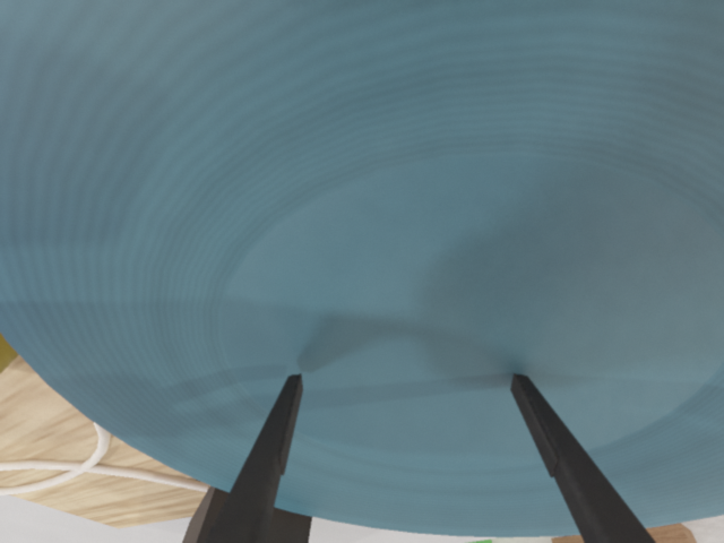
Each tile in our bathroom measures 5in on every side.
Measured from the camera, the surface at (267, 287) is 4in away.
